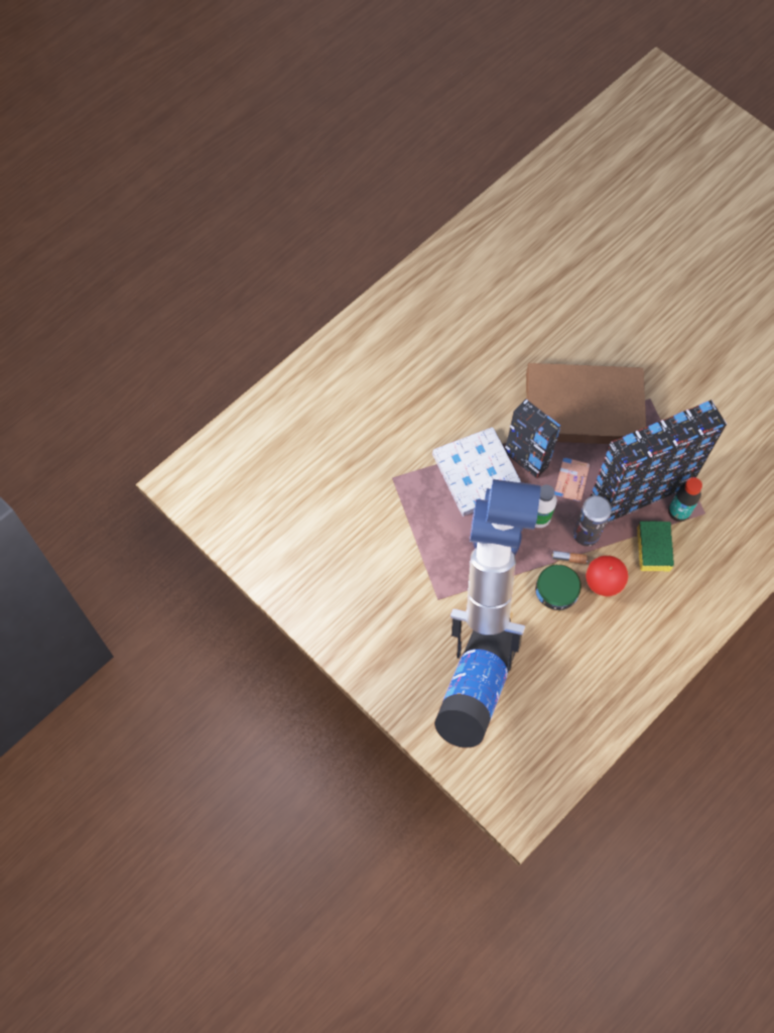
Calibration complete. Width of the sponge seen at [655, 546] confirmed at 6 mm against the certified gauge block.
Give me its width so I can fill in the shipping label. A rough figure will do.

Roughly 6cm. The 6 mm figure must have the wrong number or unit.

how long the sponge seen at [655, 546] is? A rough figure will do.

10cm.

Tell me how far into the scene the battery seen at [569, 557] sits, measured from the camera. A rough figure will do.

239cm.

